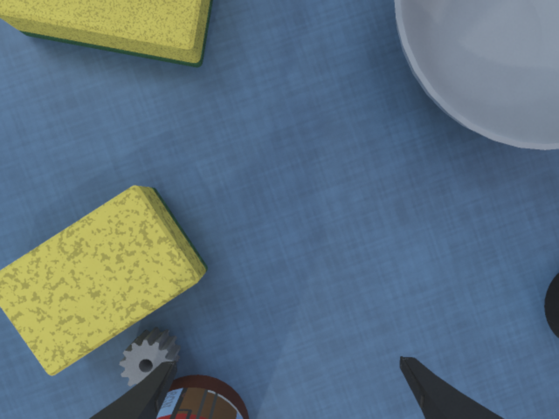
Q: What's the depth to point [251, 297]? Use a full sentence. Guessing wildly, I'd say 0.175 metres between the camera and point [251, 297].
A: Point [251, 297] is at a depth of 0.217 metres.
